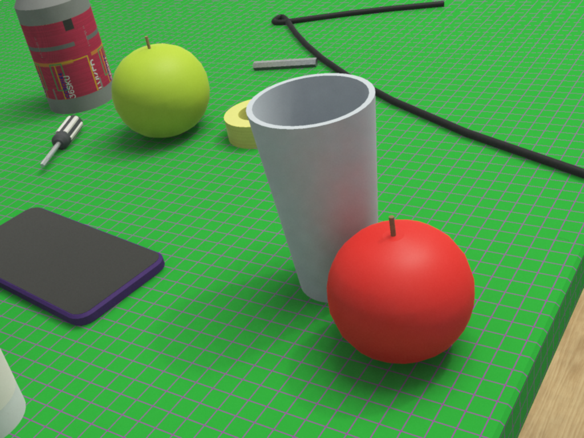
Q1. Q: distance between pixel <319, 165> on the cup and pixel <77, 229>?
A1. Somewhere around 22.5cm.

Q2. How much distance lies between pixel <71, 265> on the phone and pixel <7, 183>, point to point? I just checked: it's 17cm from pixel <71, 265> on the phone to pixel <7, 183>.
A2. I get 17cm.

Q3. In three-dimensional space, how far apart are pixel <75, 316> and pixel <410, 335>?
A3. It comes to 19.9cm.

